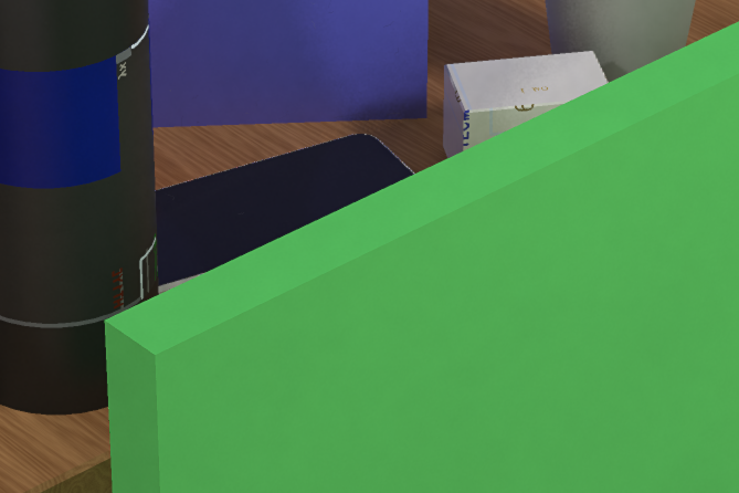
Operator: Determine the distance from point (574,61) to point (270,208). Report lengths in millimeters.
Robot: approximately 145 millimetres
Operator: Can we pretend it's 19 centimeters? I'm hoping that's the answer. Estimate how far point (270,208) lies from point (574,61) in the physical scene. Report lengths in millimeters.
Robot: approximately 145 millimetres
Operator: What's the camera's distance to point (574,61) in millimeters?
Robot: approximately 1499 millimetres
